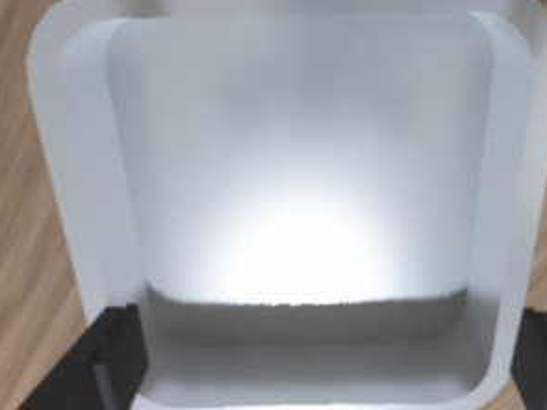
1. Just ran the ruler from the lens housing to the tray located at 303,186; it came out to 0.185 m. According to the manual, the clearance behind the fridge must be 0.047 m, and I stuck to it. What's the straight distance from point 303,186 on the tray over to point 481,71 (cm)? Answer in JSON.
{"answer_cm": 7}
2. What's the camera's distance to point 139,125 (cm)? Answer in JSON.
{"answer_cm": 18.1}
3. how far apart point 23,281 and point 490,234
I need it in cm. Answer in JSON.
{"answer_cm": 17.7}
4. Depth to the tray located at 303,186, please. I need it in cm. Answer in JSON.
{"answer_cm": 18.5}
